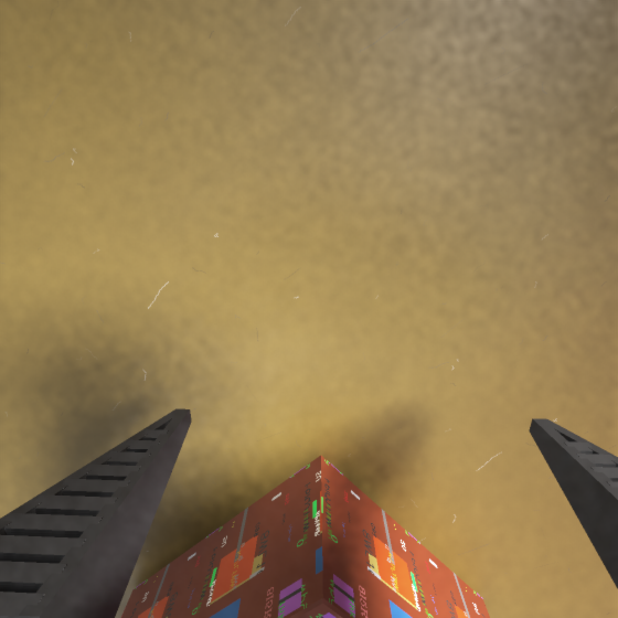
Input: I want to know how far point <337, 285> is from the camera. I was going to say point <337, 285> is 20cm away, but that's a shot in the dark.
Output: 13.7cm or so.
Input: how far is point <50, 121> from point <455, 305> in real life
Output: Straight line: 14.7cm.
